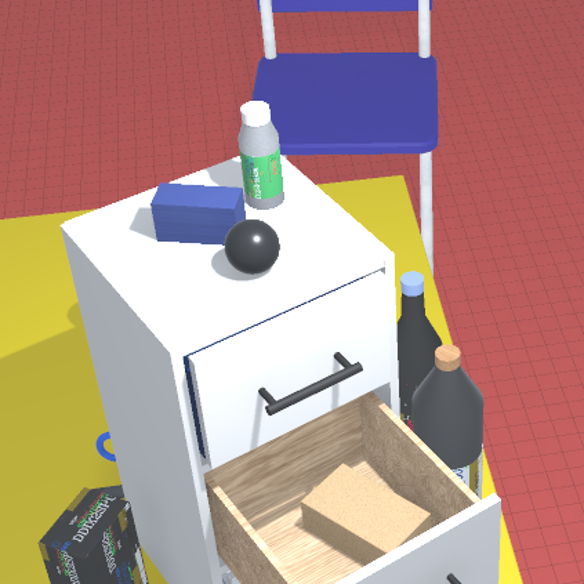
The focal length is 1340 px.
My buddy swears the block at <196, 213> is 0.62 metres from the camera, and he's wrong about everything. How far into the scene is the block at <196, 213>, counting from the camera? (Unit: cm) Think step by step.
Actual size ~ 6.1 cm
Opposite edges: (196, 243), (199, 185)
Size in pixels = sqrt((199 - 196)**2 + (243 - 185)**2) = 58 px
Depth = focal length * actual size / size in pixels = 1340 * 6.1 / 58 = 140.9 cm
